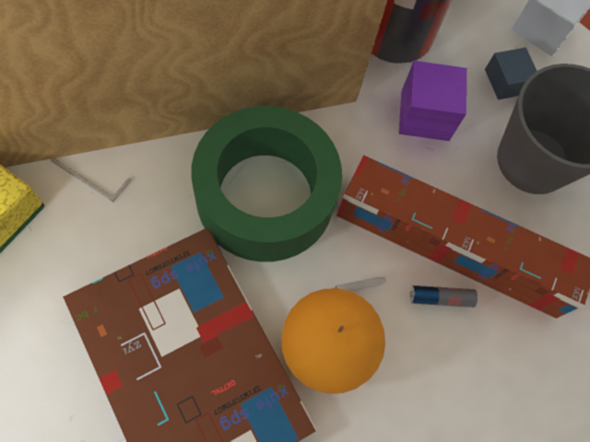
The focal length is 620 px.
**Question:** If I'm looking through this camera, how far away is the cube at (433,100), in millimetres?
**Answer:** 505 millimetres

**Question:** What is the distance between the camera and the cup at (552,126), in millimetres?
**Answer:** 541 millimetres

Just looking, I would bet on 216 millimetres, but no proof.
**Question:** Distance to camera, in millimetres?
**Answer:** 541 millimetres

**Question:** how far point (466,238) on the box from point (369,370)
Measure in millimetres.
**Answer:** 126 millimetres

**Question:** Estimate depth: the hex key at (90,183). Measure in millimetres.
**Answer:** 503 millimetres

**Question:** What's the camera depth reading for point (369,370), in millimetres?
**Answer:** 416 millimetres

